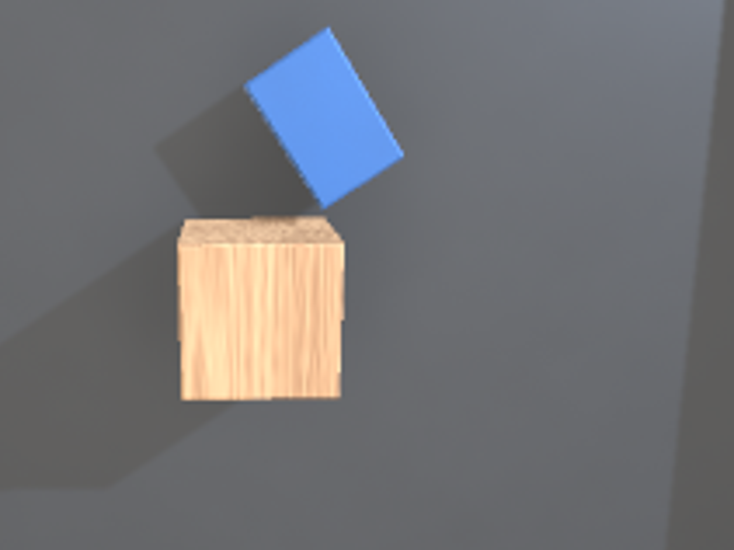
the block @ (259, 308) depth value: 19.8cm
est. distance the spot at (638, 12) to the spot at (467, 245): 8.6cm
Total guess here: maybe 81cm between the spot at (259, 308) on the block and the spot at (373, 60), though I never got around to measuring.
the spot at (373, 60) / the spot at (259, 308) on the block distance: 8.8cm
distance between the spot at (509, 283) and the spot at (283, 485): 10.6cm
